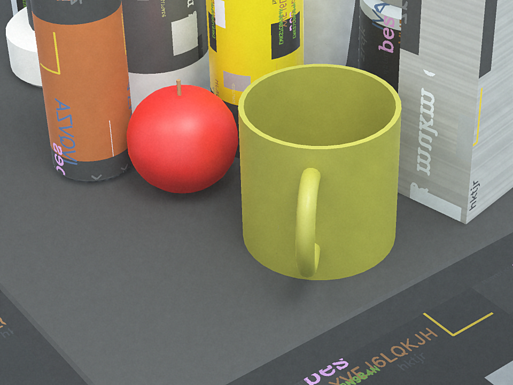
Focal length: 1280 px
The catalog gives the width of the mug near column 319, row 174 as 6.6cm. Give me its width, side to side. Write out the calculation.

Actual size = 6.6 cm, as given
So the width is 6.6 cm.
